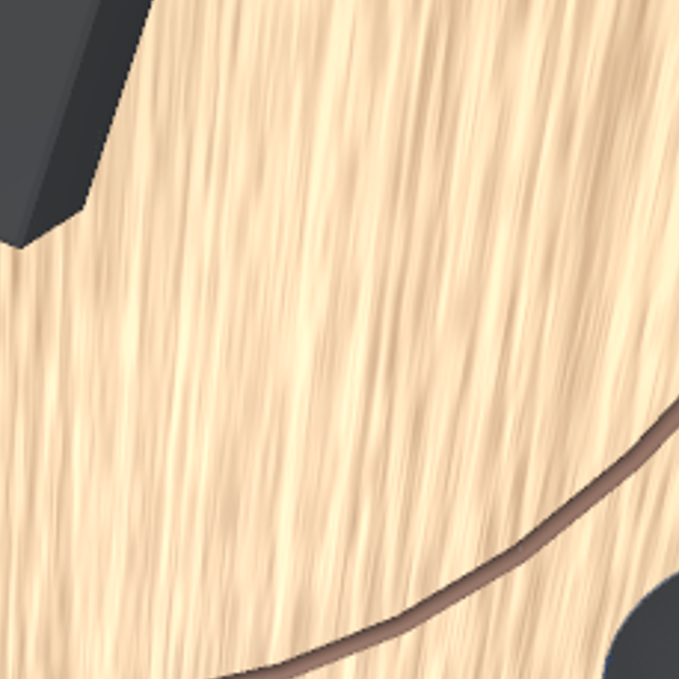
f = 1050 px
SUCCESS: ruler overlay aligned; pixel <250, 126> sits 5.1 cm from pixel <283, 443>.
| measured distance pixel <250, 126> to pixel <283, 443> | 5.1 cm |
